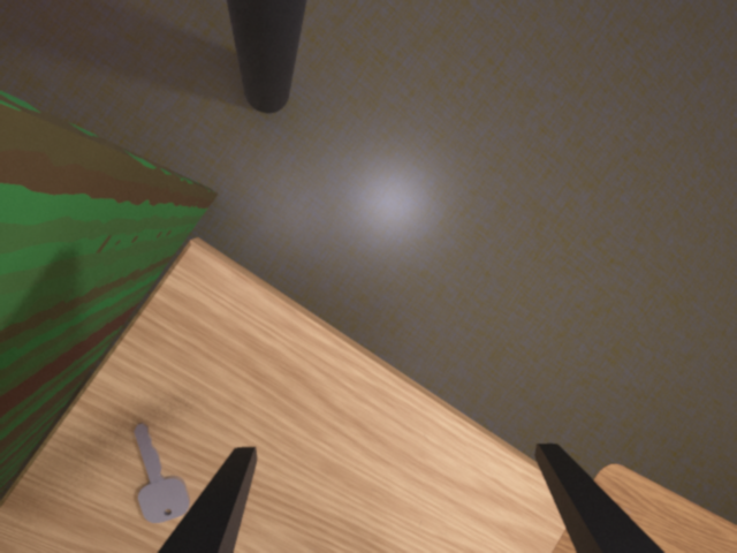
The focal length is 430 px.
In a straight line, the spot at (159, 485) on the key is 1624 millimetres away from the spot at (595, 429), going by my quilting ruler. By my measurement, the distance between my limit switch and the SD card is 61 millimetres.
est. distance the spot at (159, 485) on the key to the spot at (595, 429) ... 1624 millimetres
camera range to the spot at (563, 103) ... 1343 millimetres
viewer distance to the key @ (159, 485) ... 305 millimetres
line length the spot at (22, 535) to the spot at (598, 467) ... 1752 millimetres
